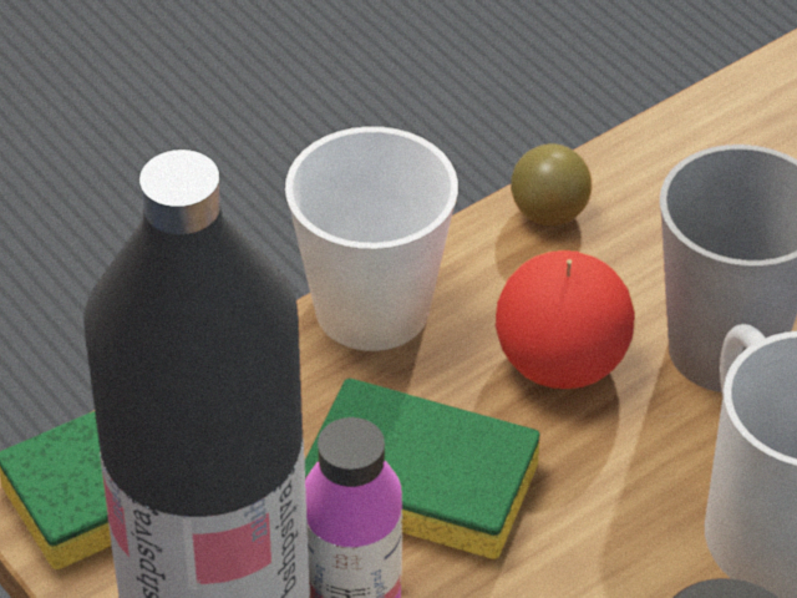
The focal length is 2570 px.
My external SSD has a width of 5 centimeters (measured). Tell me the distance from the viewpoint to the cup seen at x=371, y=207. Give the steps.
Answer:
True span ≈ 11.3 cm
Endpoints: (336, 340), (385, 129)
Span in the image = √((385 − 336)² + (340 − 129)²) = 217 px
Distance from the camera = focal length × true span / span in the image = 2570 × 11.3 / 217 = 133.8 cm
